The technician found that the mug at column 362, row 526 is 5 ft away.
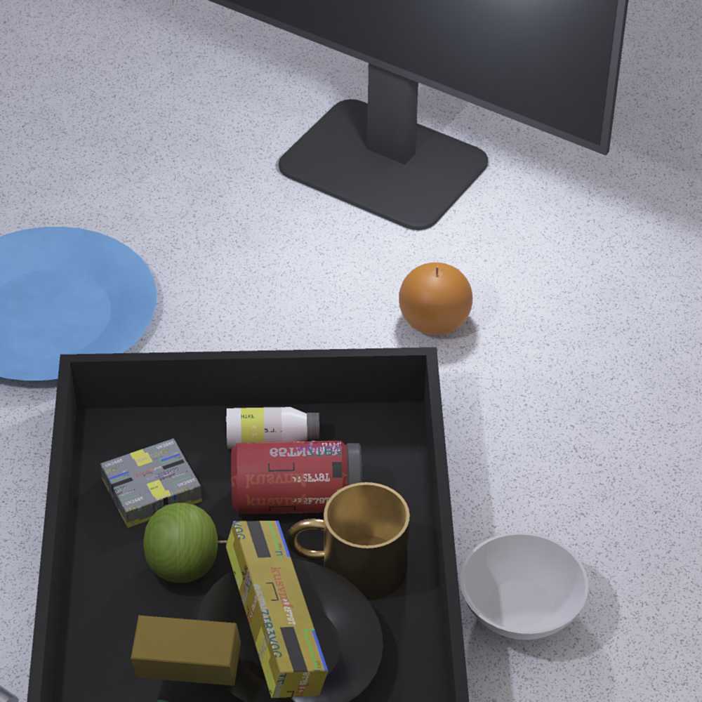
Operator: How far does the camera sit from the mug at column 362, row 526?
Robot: 5 ft
